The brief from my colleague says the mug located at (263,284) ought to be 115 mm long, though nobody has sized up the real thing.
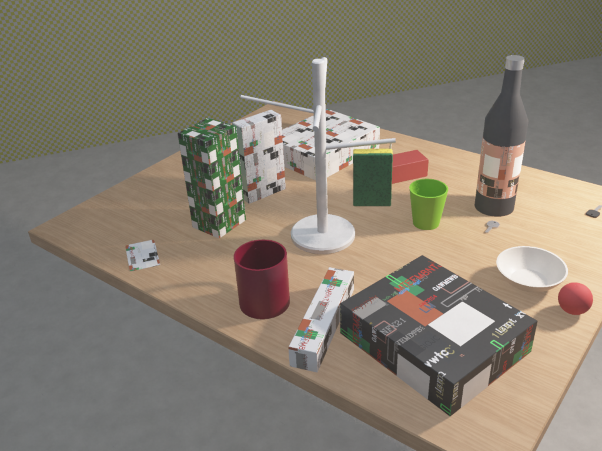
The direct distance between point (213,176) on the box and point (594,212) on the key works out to 727 mm.
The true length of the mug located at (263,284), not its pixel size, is 128 mm.
